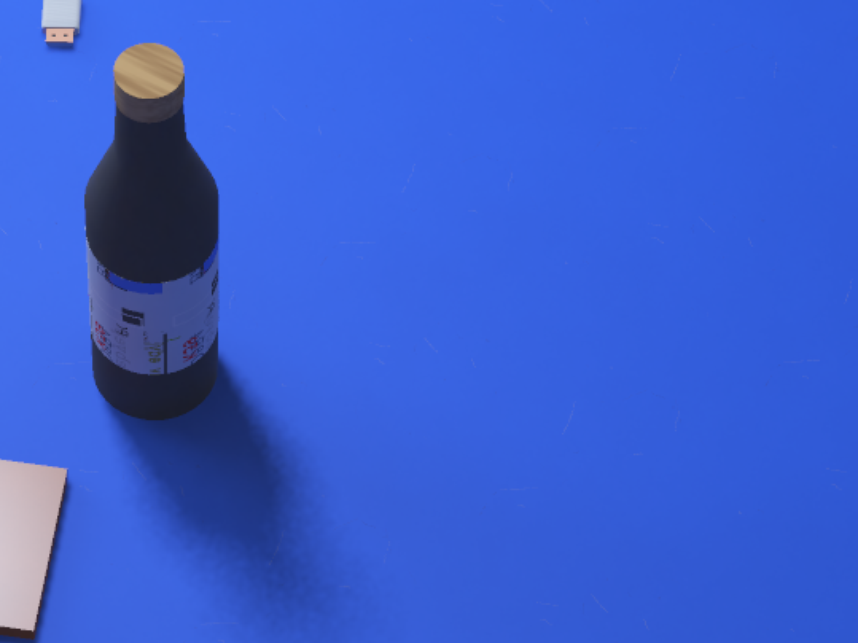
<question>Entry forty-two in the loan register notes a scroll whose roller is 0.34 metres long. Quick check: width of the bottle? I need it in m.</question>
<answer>Approx. 0.06 m</answer>
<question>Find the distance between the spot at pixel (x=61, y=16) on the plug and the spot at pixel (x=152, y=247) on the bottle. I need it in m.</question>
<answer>Approx. 0.28 m</answer>
